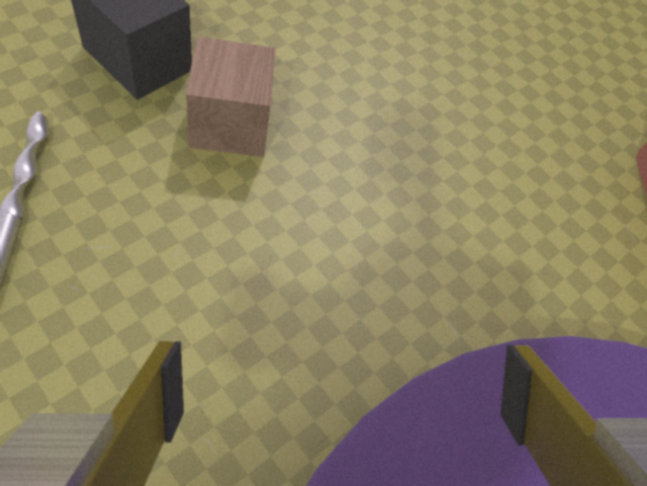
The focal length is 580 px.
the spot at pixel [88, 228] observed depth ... 244 millimetres
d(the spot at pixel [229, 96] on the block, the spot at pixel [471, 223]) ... 127 millimetres
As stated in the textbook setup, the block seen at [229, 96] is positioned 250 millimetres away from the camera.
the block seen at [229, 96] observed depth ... 250 millimetres
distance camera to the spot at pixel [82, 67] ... 291 millimetres
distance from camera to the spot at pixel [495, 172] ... 302 millimetres
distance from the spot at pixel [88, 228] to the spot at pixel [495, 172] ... 200 millimetres
